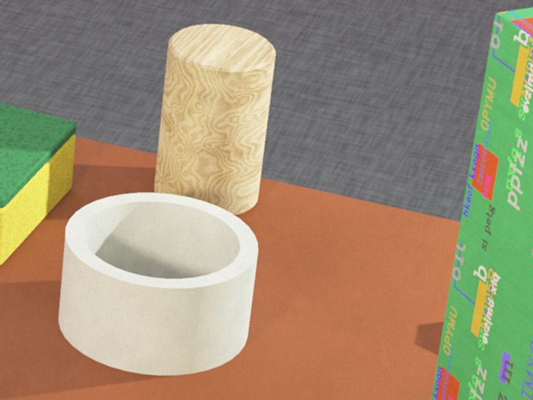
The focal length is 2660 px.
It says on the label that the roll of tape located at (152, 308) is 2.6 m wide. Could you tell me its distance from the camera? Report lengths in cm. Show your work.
2.6 m can't be right, so I'll go by the picture.
Real size ~ 9.1 cm
Edge pixels: (62, 275), (252, 292)
Size in the image = sqrt((252 - 62)**2 + (292 - 275)**2) = 191 px
Distance from the camera = focal length * real size / size in the image = 2660 * 9.1 / 191 = 126.7 cm
